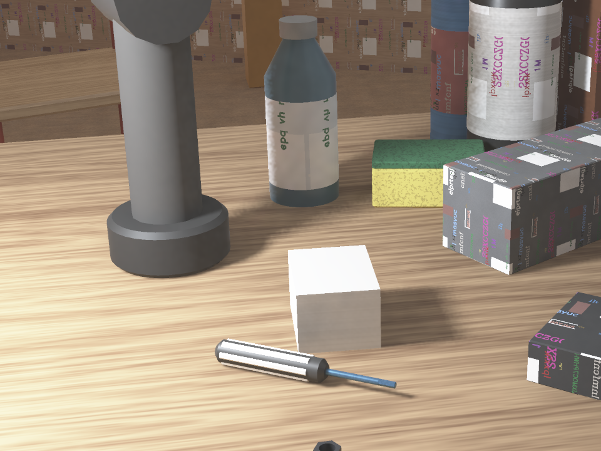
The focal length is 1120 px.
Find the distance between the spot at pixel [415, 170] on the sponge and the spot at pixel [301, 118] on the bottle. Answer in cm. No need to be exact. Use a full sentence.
The spot at pixel [415, 170] on the sponge and the spot at pixel [301, 118] on the bottle are 10 cm apart.
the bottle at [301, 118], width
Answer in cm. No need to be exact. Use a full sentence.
The true width of the bottle at [301, 118] is 6 cm.
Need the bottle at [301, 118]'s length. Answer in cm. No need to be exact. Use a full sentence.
The span of the bottle at [301, 118] along its longest direction is 15 cm.
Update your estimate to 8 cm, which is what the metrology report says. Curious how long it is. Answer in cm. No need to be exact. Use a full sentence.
The span of the bottle at [301, 118] along its longest direction is 8 cm.
